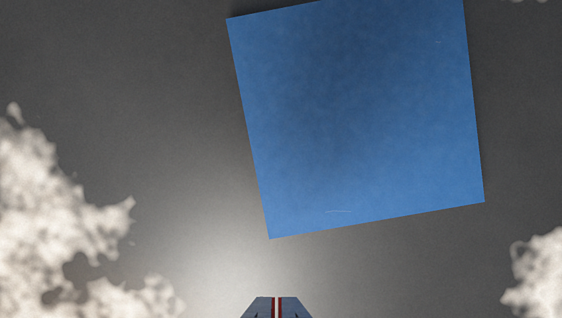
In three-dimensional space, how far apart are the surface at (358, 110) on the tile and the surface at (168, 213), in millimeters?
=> 87
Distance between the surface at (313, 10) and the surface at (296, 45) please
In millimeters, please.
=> 14
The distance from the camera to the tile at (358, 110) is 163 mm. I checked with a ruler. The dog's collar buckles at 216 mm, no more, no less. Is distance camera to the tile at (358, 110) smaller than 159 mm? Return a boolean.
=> false
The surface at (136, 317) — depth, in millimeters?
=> 186
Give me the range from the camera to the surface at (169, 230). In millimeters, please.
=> 179
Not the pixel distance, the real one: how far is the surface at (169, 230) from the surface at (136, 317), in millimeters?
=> 45
